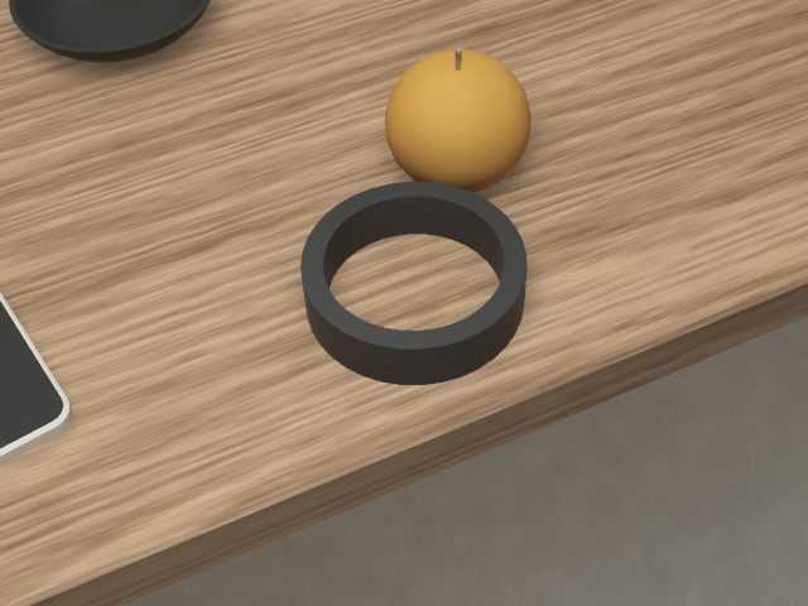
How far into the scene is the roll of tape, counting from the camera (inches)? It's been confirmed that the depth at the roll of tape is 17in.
17

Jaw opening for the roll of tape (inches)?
2.9

